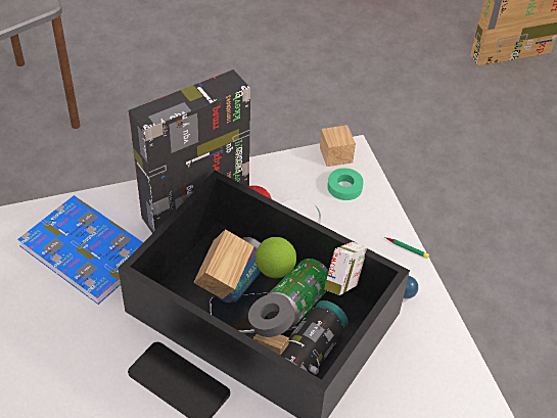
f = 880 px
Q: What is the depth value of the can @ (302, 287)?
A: Its depth is about 4.6 feet.
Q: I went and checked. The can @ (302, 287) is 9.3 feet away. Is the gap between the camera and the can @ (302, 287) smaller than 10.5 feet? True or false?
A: True.
